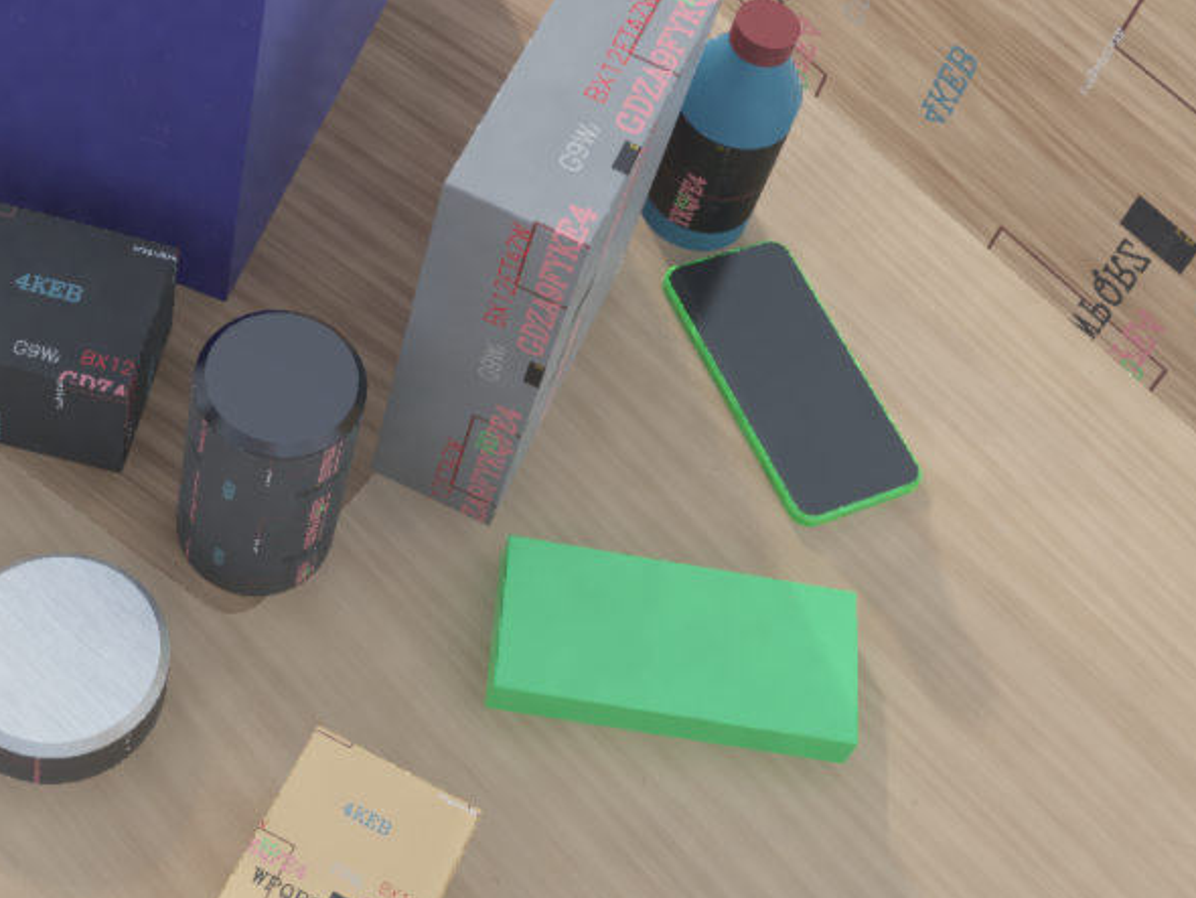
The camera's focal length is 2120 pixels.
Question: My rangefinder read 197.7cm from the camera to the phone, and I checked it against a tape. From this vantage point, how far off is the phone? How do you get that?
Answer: Depth ≈ 197.7 cm (as stated)
No estimate is needed, so the answer is 197.7 cm.
